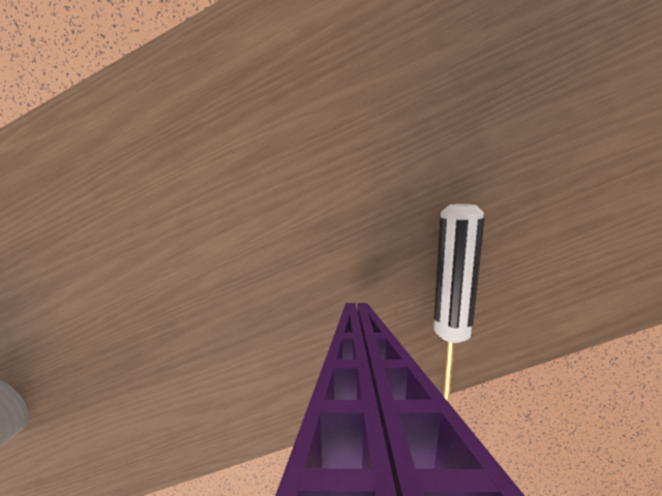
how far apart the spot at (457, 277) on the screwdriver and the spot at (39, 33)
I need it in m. 0.2
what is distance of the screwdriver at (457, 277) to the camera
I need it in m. 0.11
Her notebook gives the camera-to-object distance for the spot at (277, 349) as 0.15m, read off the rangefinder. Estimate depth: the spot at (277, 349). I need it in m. 0.15
